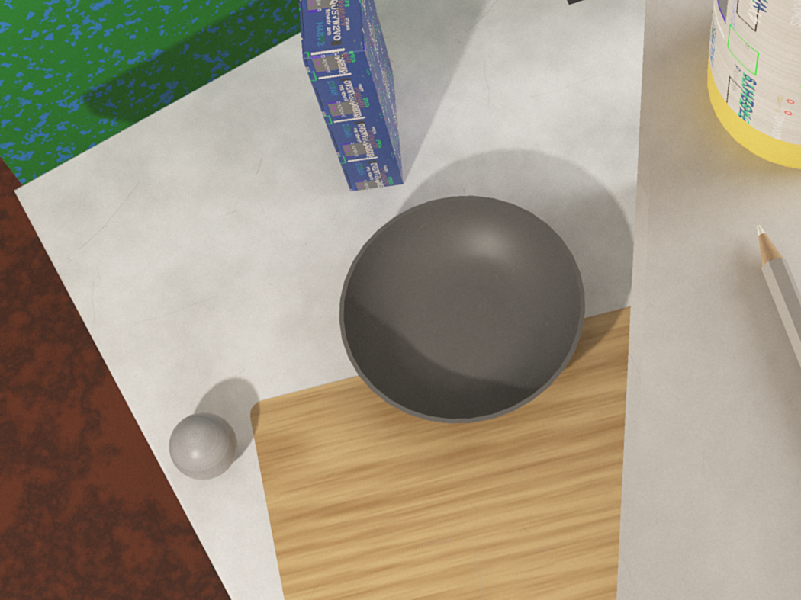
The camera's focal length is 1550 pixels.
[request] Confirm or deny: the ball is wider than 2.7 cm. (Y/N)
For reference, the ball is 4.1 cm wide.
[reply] Y.
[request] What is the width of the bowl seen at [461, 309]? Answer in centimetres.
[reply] Roughly 15.5 cm.
